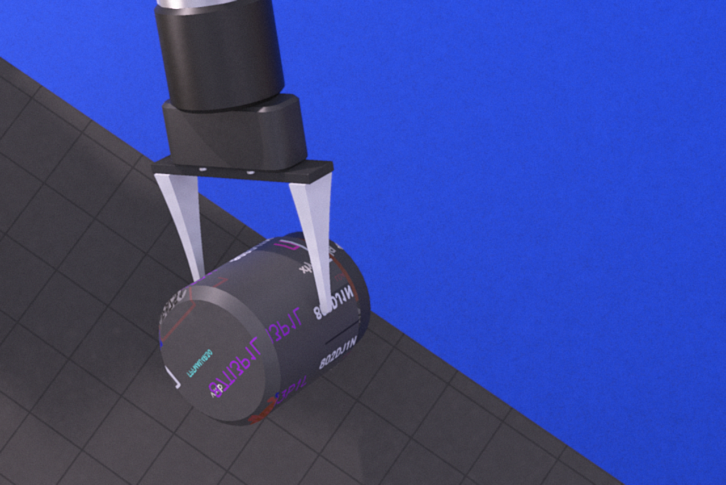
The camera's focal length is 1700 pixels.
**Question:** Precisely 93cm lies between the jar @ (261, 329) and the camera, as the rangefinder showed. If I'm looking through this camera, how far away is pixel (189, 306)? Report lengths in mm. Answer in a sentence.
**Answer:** Pixel (189, 306) is at a depth of 948 mm.

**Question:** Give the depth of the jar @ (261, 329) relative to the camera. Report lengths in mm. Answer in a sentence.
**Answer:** The jar @ (261, 329) has a depth from the camera of 930 mm.

